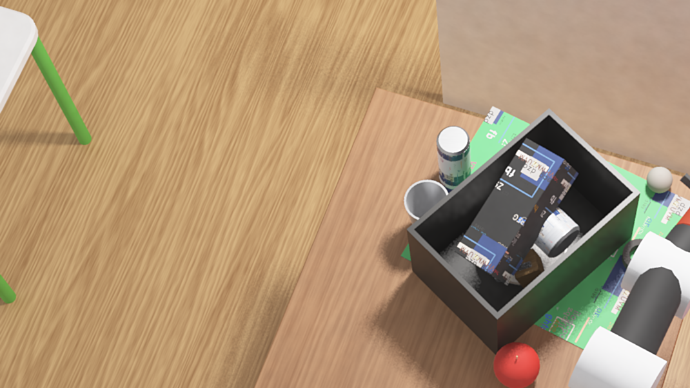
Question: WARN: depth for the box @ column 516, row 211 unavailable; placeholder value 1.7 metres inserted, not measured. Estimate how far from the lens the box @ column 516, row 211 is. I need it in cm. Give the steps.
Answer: Physical size ≈ 20.3 cm
Edge pixels: (480, 268), (553, 153)
Apparent size = √((553 - 480)² + (268 - 153)²) = 136 px
Focal length ≈ 1590 px
Distance from the camera = focal length × physical size / apparent size = 1590 × 20.3 / 136 = 237.3 cm
